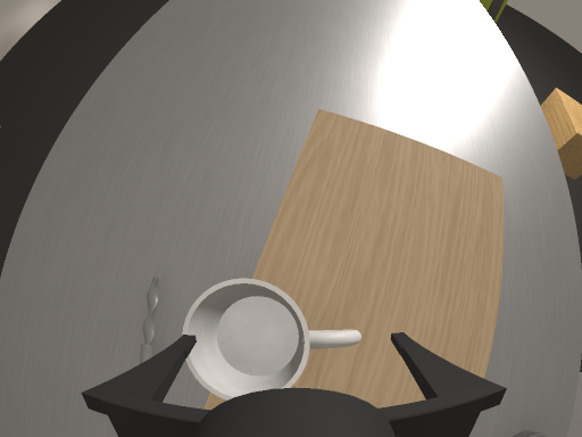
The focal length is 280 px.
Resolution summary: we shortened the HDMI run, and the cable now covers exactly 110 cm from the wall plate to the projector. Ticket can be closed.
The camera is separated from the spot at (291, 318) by 21.4 cm.
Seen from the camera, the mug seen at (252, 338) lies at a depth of 20.7 cm.
